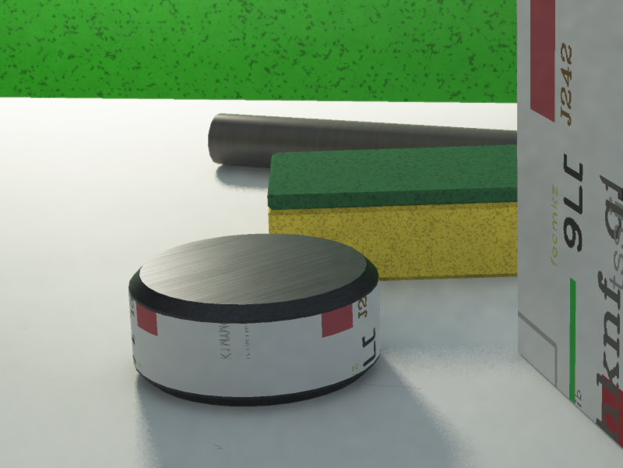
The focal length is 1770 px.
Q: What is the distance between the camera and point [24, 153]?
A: 90.9cm
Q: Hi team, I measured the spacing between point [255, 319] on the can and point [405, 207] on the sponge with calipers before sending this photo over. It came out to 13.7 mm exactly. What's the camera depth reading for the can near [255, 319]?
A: 56.2cm
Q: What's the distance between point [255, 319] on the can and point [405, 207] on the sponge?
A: Roughly 13.7cm. The 13.7 mm figure must have the wrong number or unit.
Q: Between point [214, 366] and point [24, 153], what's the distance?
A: 37cm
